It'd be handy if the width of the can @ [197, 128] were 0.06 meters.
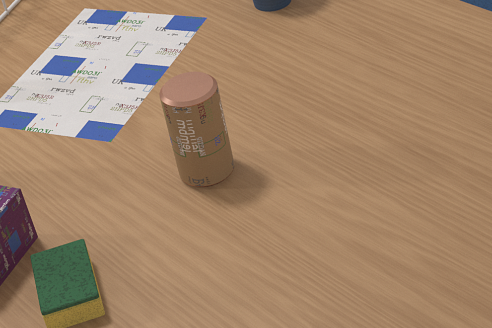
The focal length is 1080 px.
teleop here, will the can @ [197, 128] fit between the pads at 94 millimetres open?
yes
